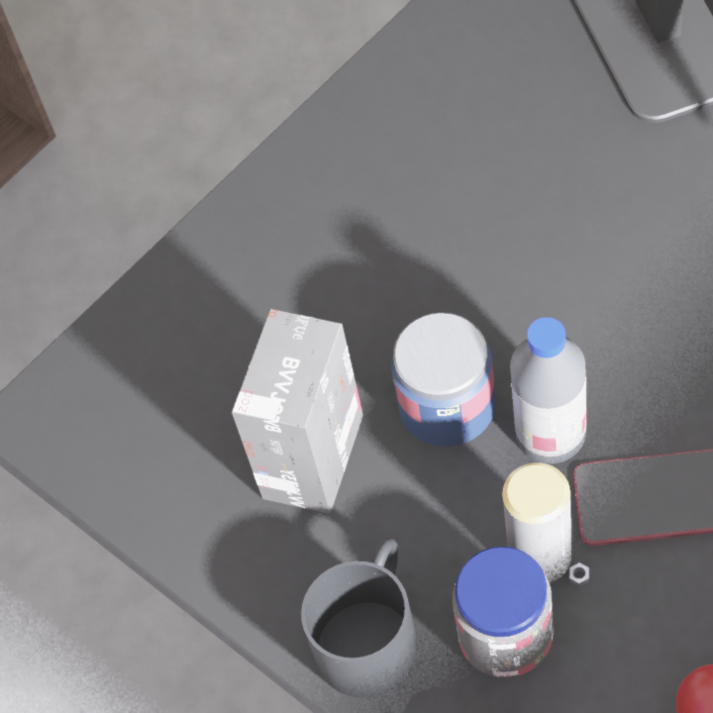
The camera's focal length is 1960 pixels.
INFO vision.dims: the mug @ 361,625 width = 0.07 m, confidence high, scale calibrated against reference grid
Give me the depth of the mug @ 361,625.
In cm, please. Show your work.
Actual span ≈ 7.0 cm (as stated)
Endpoints: (305, 633), (410, 611)
Span in pixels = √((410 - 305)² + (633 - 611)²) = 107 px
Distance from the camera = focal length · actual span / span in pixels = 1960 · 7.0 / 107 = 128.2 cm
